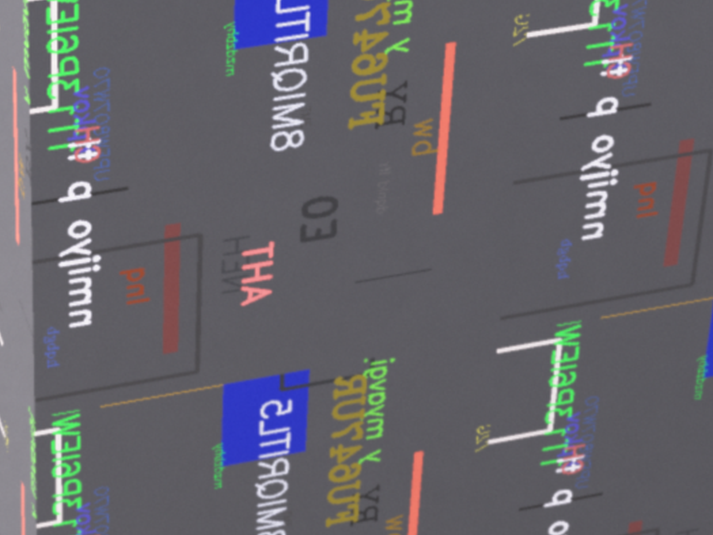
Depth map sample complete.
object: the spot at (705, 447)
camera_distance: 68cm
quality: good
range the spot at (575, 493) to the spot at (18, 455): 11cm
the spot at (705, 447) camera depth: 68cm
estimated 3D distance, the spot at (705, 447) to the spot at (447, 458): 5cm
